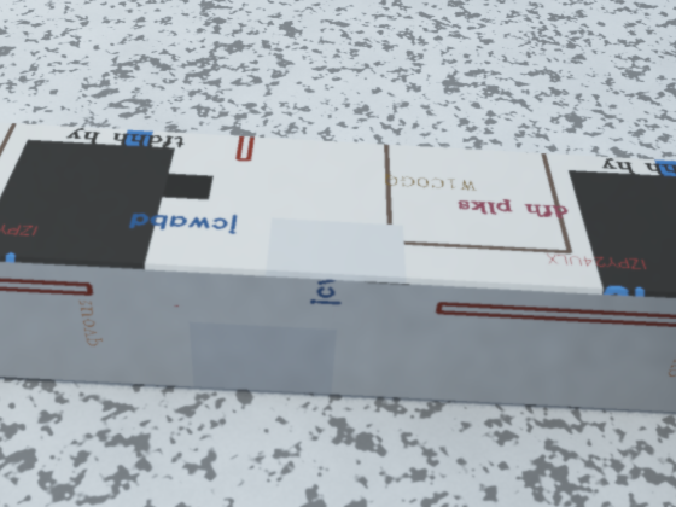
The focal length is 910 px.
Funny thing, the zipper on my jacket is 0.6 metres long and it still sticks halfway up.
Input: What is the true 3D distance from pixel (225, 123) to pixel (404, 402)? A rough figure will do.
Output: 0.11 metres
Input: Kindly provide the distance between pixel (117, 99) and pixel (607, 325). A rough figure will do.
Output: 0.16 metres
